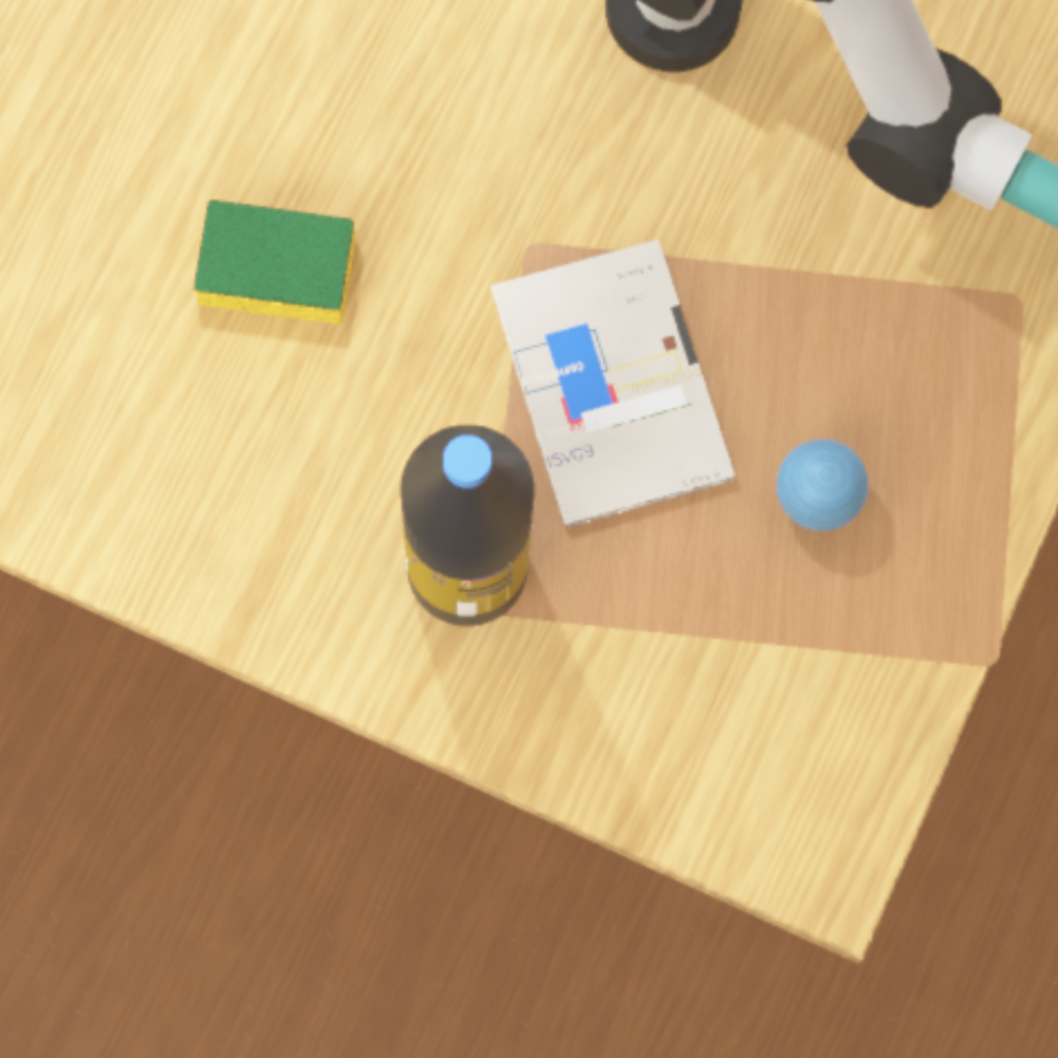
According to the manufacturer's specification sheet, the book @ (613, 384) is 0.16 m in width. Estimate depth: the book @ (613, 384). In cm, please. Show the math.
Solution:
Actual span ≈ 16.0 cm (from the question)
Endpoints: (527, 409), (696, 356)
Apparent span = √((696 − 527)² + (409 − 356)²) = 177 px
Focal length ≈ 3120 px
Depth = focal length × actual span ÷ apparent span = 3120 × 16.0 ÷ 177 = 282.0 cm
